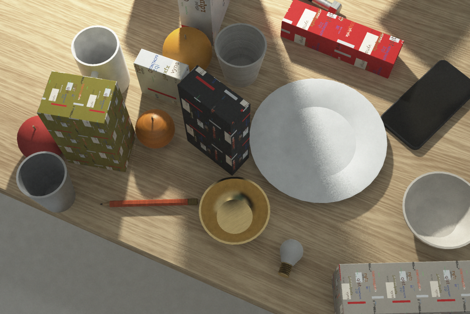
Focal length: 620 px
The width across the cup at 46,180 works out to 9.4 cm.
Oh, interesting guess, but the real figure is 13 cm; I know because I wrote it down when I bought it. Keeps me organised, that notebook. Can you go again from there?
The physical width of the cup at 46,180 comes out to 13 cm.
